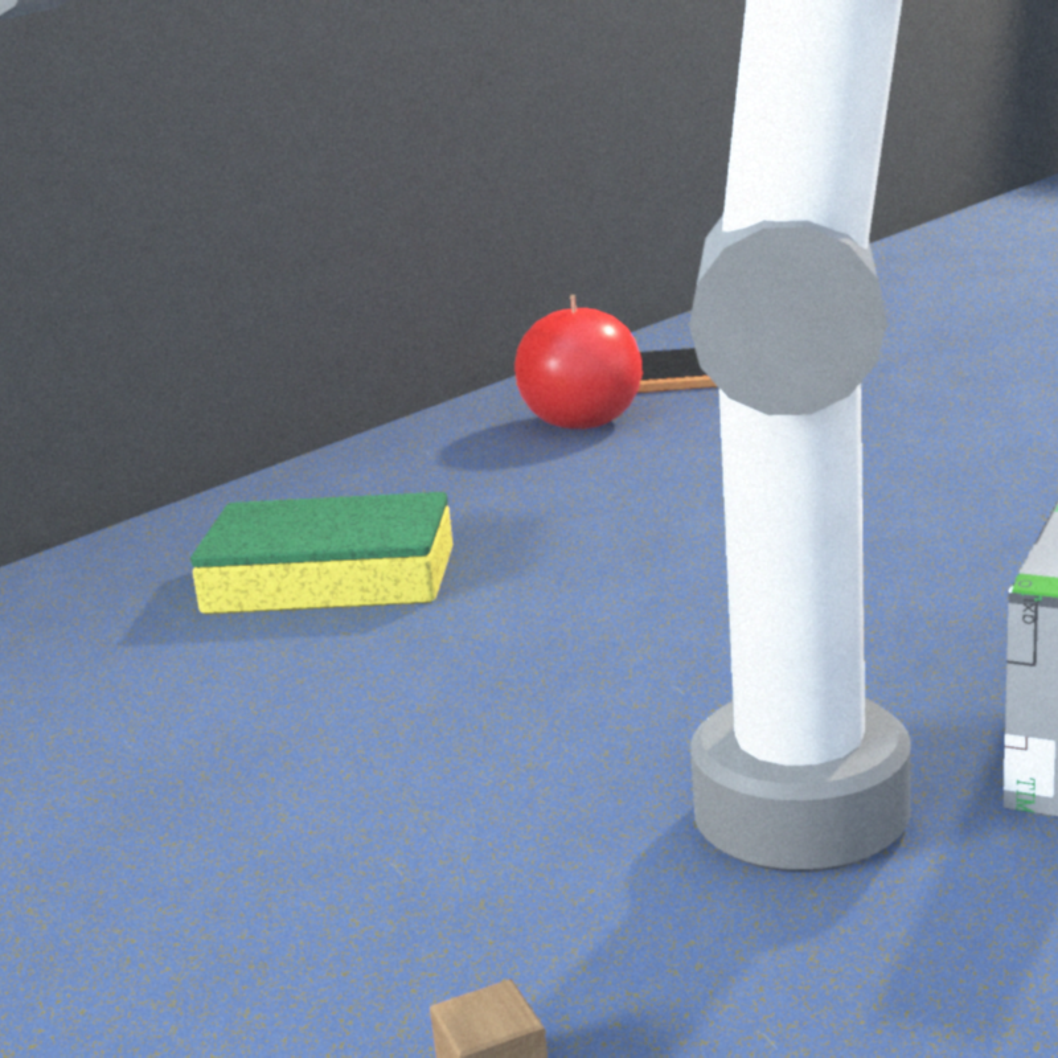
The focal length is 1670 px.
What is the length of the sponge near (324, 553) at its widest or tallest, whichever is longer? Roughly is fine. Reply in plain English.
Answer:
Looks like 12cm.
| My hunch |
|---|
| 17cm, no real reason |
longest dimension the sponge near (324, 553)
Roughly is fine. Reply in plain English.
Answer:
Maybe 12cm.
